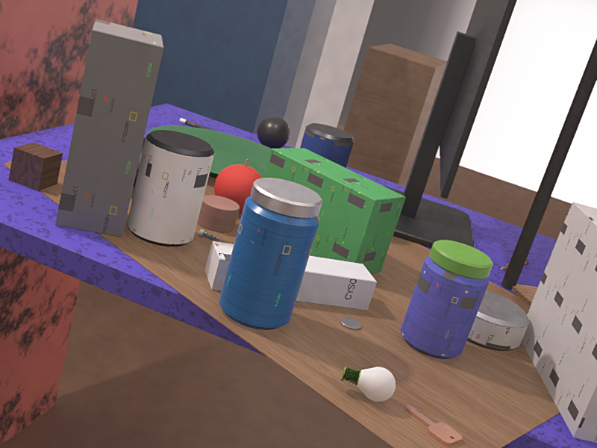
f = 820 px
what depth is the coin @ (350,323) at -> Roughly 819 mm
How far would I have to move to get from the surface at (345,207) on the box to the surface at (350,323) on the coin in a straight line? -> Roughly 163 mm
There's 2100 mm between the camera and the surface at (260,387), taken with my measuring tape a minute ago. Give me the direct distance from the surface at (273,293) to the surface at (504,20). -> Roughly 382 mm
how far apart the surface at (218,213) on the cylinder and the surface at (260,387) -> Roughly 1213 mm
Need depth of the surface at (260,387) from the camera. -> 2100 mm
